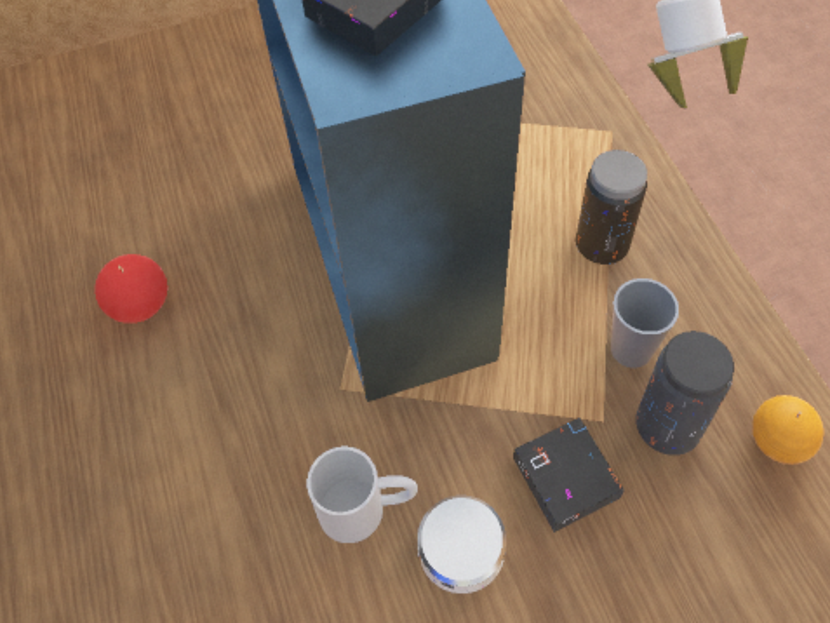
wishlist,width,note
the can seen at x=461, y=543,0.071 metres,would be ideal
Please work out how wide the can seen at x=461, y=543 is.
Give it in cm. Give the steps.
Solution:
Distance ≈ 85.6 cm
Edge pixels: (418, 544), (505, 544)
Span in the image = 505 - 418 = 87 px
Focal length ≈ 900 px
True span = distance * span in the image / focal length = 85.6 * 87 / 900 = 8.3 cm
